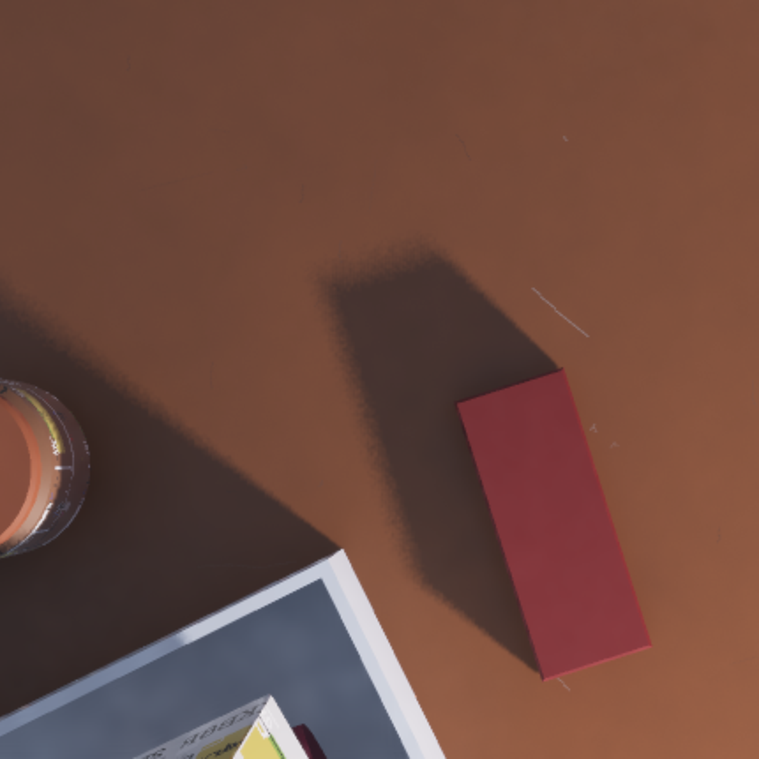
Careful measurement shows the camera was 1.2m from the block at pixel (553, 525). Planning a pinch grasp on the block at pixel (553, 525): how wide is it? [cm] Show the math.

Depth = 120.0 cm (from the question)
Edges: (497, 542), (608, 506)
Span in pixels = √((608 − 497)² + (542 − 506)²) = 117 px
Focal length ≈ 2810 px
True span = depth × span in pixels ÷ focal length = 120.0 × 117 ÷ 2810 = 5.0 cm
